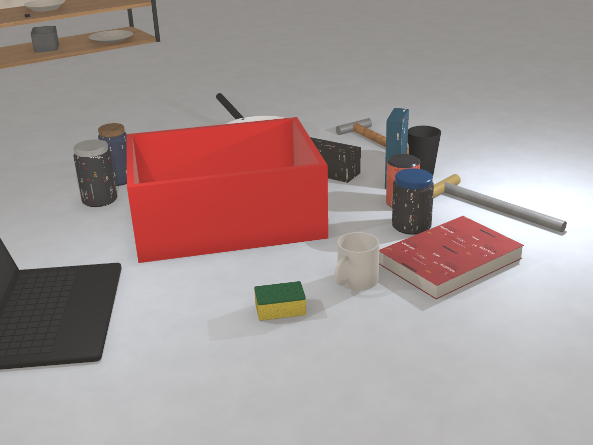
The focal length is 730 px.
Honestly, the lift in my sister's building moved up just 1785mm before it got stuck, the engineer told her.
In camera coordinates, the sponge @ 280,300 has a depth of 1291mm.
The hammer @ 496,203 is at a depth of 1640mm.
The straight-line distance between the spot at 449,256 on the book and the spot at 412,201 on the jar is 160mm.
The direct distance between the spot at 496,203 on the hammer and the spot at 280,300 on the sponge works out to 618mm.
